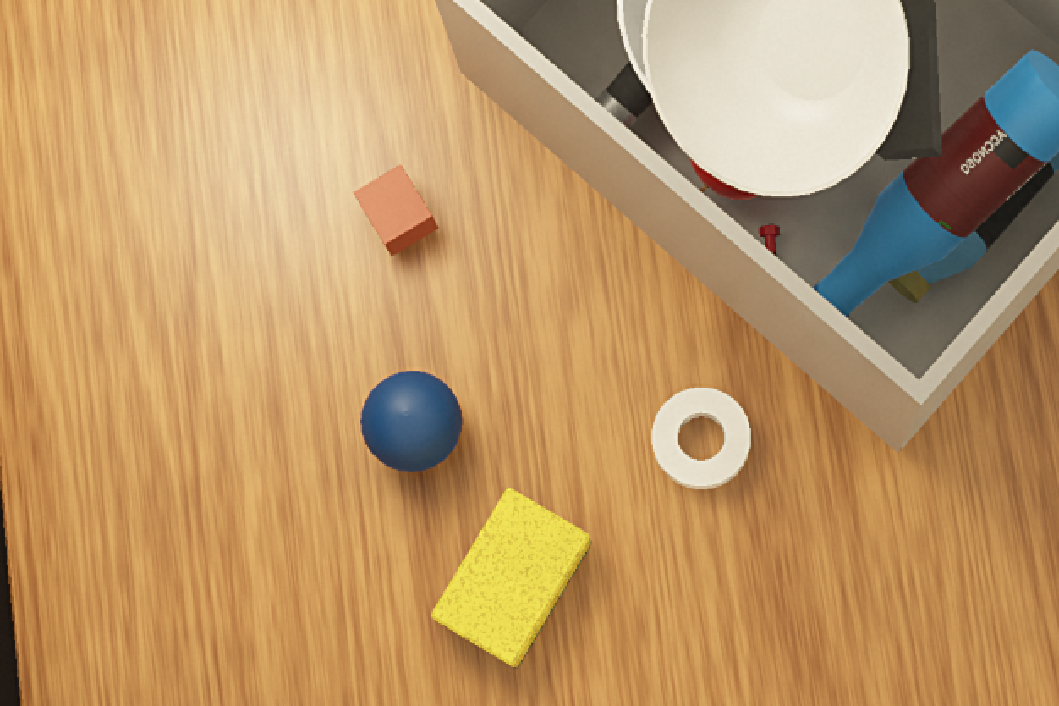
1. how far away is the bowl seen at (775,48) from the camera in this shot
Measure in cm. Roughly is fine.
169 centimeters.
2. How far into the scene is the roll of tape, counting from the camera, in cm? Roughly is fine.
179 centimeters.
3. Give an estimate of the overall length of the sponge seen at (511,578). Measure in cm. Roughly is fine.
10 centimeters.
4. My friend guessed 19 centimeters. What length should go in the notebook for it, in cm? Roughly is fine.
10 centimeters.
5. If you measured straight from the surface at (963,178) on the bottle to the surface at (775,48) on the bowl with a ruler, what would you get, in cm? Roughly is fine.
15 centimeters.
